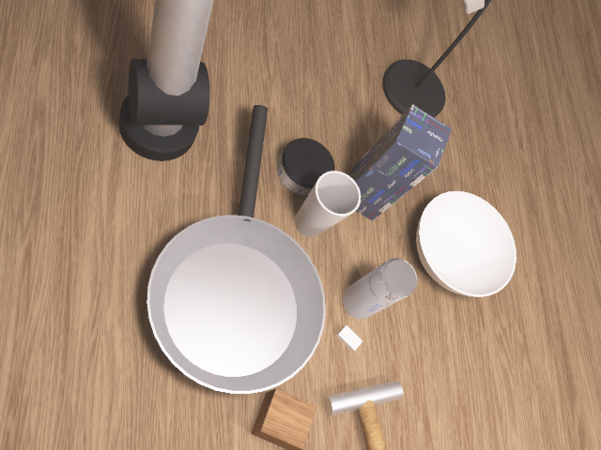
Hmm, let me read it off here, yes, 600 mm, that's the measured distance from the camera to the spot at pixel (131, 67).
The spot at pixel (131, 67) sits 600 mm from the camera.
